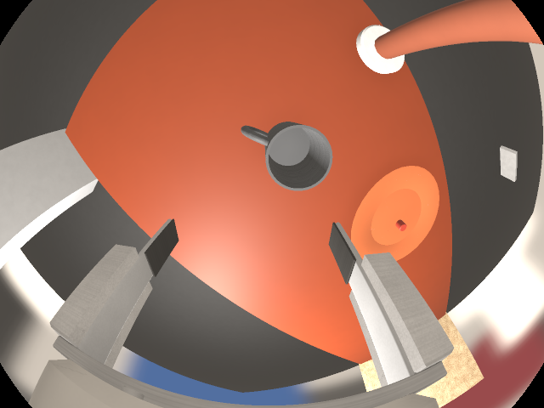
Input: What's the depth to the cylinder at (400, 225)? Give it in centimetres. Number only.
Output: 35.6
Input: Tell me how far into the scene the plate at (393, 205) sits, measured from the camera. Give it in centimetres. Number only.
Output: 35.3
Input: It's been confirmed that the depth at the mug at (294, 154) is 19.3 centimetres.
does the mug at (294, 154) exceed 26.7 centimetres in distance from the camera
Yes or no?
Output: No
